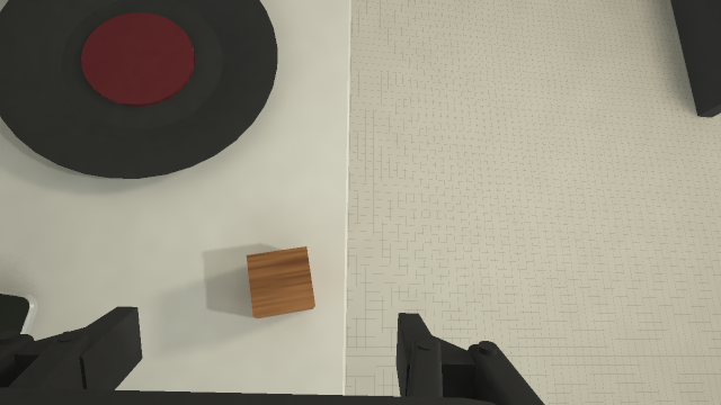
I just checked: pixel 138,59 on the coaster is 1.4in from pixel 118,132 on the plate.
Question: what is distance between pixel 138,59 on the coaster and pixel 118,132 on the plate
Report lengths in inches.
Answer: 1.4in

